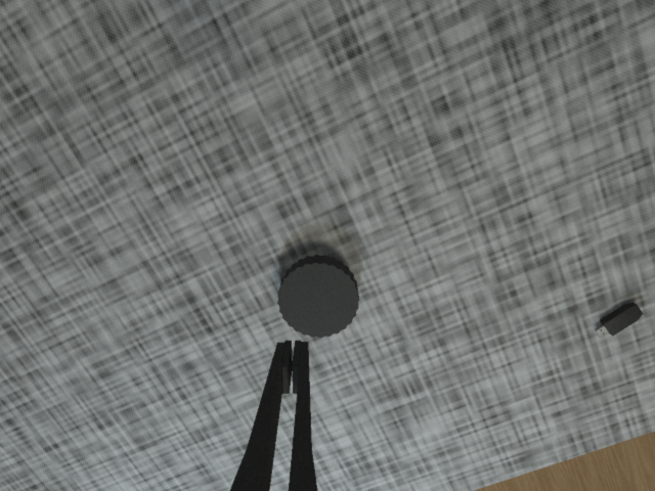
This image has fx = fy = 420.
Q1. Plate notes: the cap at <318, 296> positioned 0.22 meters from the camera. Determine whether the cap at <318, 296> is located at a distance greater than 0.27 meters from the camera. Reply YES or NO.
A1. NO

